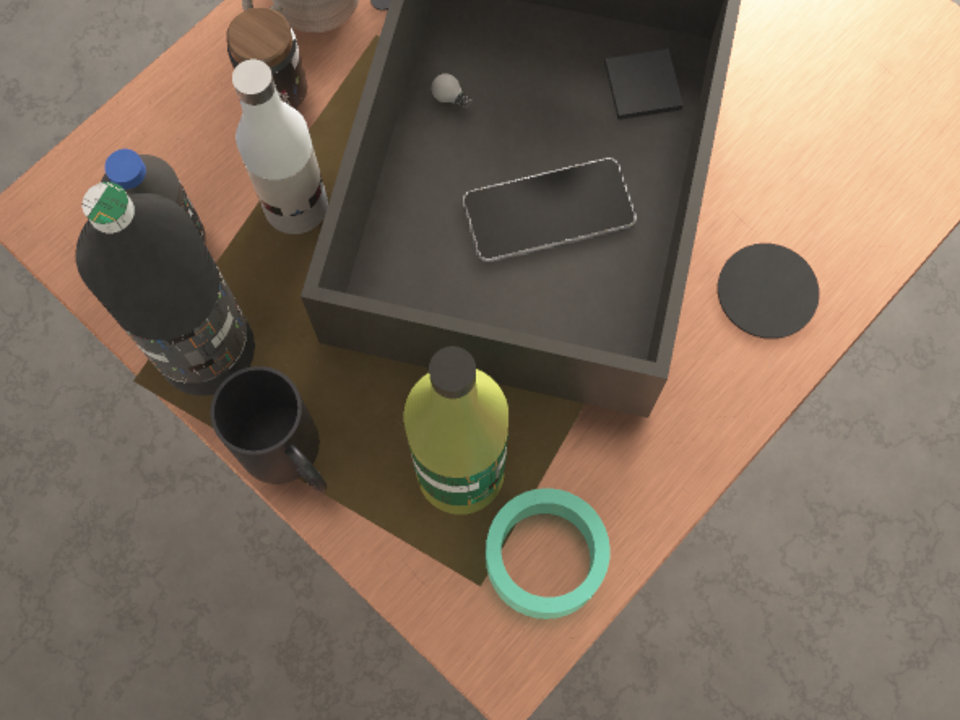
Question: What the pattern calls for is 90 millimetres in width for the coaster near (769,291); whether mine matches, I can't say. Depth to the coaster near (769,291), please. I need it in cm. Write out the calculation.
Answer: True size ≈ 9.0 cm
Edge pixels: (718, 291), (817, 291)
Size in pixels = 817 − 718 = 99 px
Focal length ≈ 1220 px
Distance = focal length × true size / size in pixels = 1220 × 9.0 / 99 = 110.9 cm
